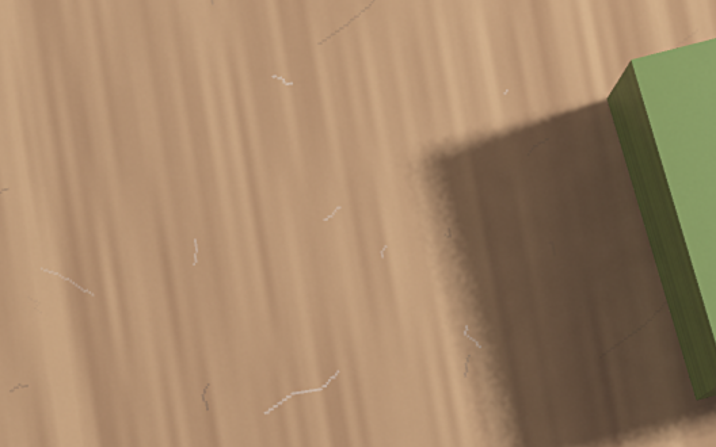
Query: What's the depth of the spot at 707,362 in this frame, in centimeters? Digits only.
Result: 45
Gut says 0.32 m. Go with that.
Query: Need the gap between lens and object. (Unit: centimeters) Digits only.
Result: 45
